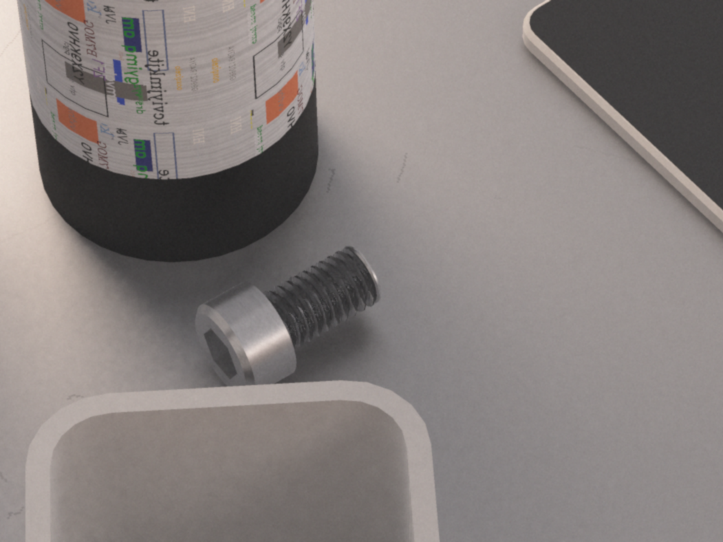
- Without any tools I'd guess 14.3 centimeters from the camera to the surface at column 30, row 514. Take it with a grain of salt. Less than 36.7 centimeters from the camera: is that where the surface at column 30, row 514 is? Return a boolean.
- False
